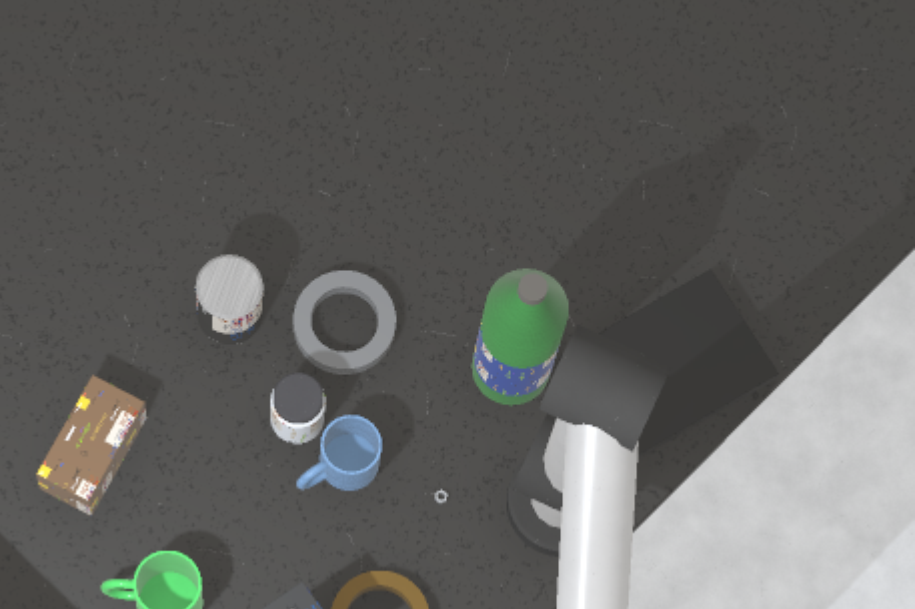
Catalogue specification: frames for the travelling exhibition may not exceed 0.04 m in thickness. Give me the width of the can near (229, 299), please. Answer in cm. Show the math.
Distance from the camera ≈ 367.3 cm
Endpoints: (197, 299), (261, 299)
Apparent span = 261 − 197 = 64 px
Focal length ≈ 3360 px
Real span = distance from the camera × apparent span ÷ focal length = 367.3 × 64 ÷ 3360 = 7.0 cm
